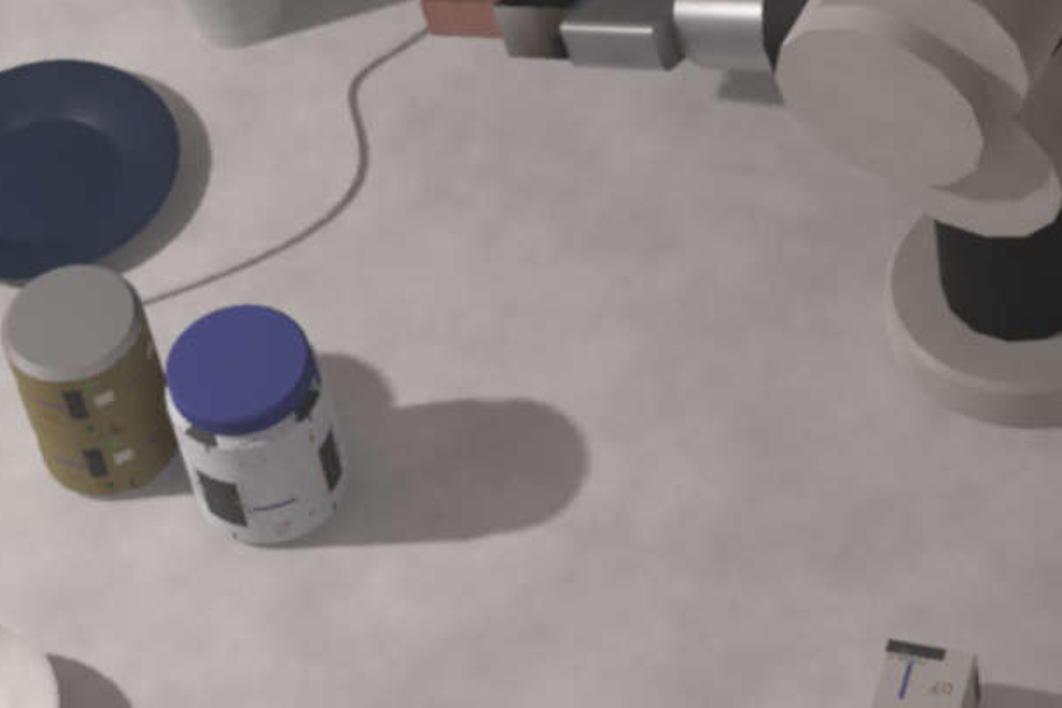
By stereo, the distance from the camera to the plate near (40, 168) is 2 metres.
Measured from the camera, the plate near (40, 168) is 2 metres away.
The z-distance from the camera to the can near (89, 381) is 1.8 metres.
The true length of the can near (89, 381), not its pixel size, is 0.1 metres.
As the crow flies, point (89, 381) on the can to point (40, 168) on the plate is 0.2 metres.
